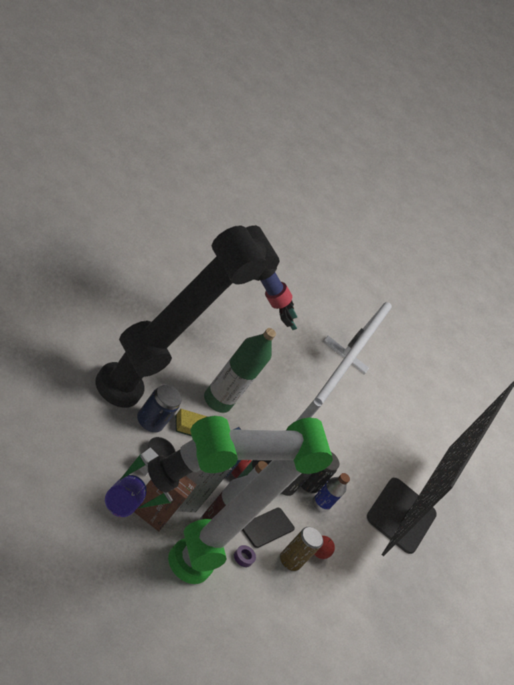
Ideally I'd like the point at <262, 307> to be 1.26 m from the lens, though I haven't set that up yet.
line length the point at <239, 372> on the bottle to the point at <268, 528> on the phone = 0.43 m
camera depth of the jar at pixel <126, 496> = 3.63 m
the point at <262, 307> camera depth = 4.79 m
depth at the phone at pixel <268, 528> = 4.22 m
